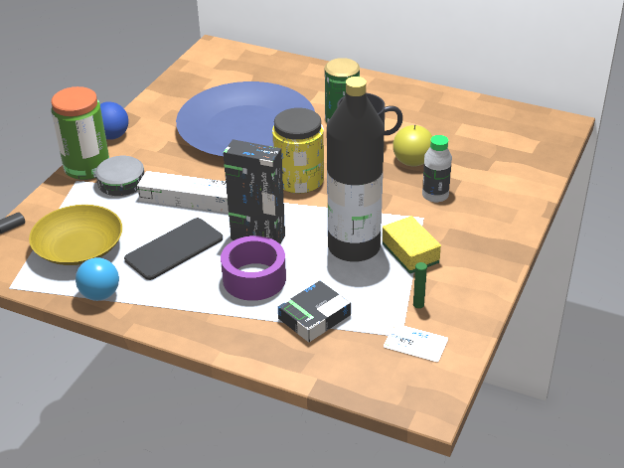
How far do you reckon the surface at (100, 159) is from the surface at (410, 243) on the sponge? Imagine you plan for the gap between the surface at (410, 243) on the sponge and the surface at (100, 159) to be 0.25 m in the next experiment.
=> 0.59 m
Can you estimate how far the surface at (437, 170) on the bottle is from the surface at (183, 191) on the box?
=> 0.44 m
